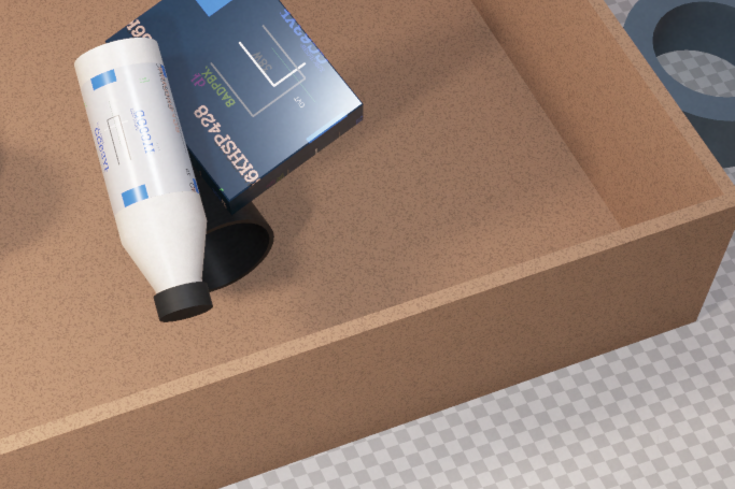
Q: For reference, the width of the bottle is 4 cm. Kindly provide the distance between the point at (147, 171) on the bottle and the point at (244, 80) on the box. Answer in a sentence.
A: The straight-line distance between the point at (147, 171) on the bottle and the point at (244, 80) on the box is 8 cm.
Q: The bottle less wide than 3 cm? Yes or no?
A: no
